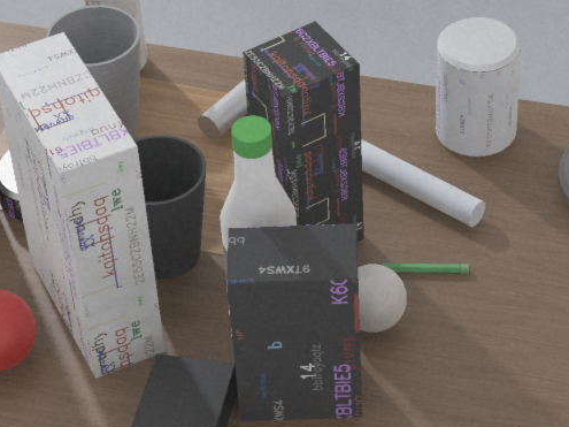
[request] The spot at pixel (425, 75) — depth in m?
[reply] Around 3.14 m
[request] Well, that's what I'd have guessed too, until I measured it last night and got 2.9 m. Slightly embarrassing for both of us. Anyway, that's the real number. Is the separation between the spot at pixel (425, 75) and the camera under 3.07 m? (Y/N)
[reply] Y
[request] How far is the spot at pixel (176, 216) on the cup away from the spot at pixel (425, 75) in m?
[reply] Around 1.44 m
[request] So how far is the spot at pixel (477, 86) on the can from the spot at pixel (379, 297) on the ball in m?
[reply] Around 0.22 m
